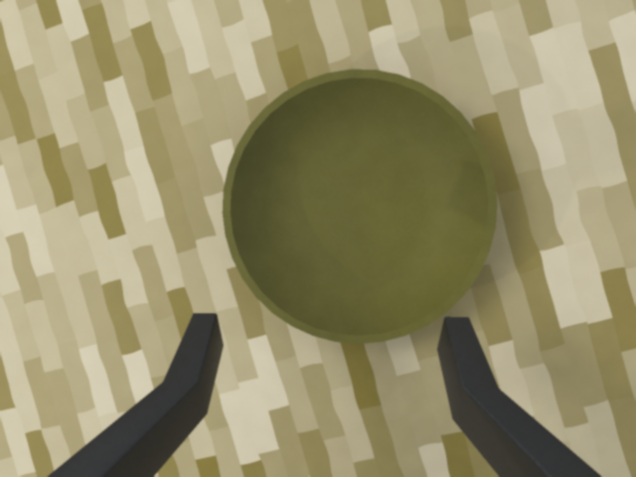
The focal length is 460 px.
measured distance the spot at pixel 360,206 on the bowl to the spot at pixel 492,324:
2.7 in
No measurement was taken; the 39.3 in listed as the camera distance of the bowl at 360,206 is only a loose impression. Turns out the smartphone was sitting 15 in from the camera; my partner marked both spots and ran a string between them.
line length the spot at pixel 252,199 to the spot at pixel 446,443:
4.8 in
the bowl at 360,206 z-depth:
6.9 in
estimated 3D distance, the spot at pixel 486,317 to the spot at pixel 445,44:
4.1 in
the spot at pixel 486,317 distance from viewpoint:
6.9 in
